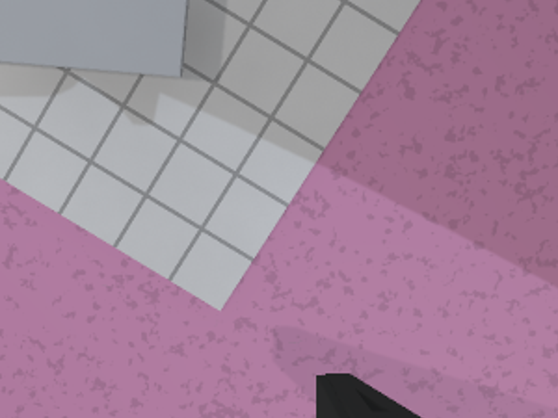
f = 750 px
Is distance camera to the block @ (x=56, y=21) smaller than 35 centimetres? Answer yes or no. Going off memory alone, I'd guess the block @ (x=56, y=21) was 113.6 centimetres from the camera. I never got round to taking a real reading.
Yes
